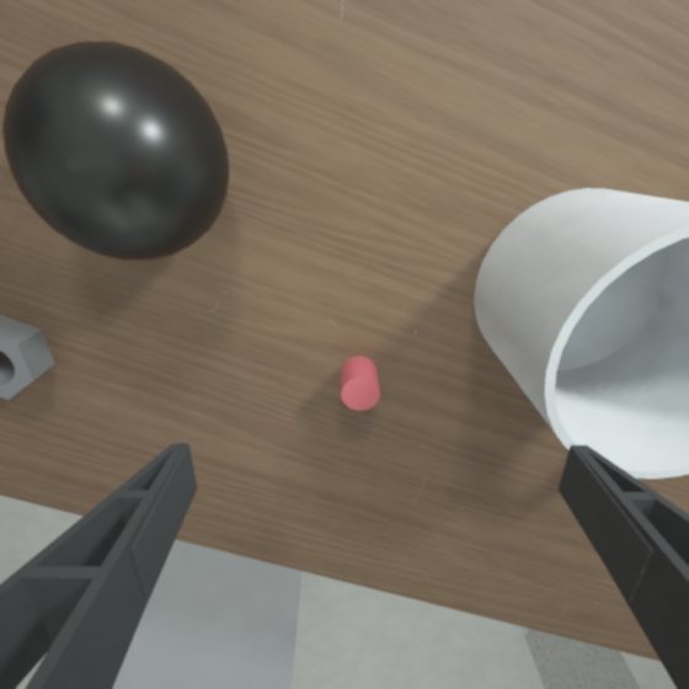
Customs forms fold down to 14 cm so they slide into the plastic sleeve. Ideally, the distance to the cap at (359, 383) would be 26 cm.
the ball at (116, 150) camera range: 12 cm
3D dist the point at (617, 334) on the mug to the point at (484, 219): 9 cm
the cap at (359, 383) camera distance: 20 cm
